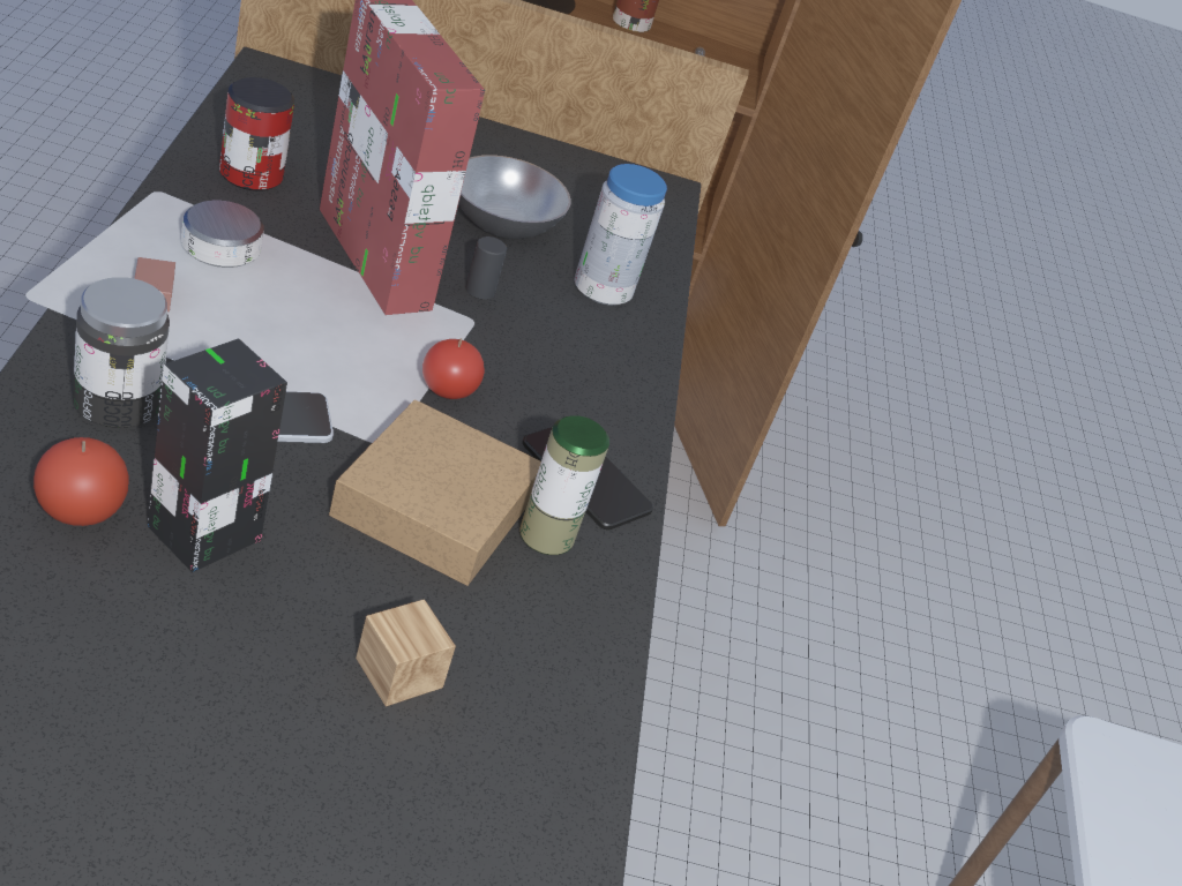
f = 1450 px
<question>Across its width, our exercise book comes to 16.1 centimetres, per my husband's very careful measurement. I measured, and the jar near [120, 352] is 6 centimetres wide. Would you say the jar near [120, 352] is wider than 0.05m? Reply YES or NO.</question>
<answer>YES.</answer>
